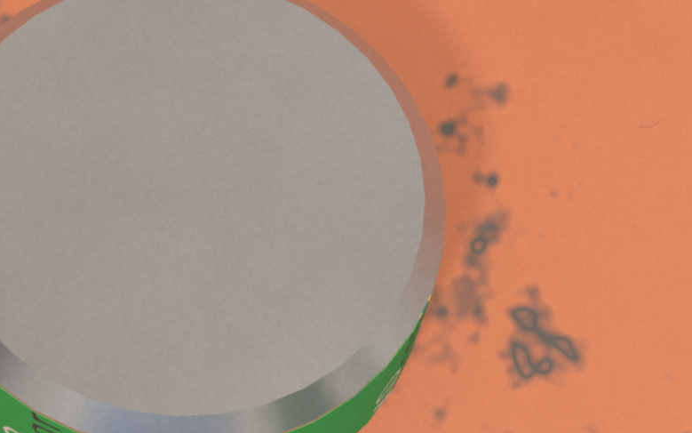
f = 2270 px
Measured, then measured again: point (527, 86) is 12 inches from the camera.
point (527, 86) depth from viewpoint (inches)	12
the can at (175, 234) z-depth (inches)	10
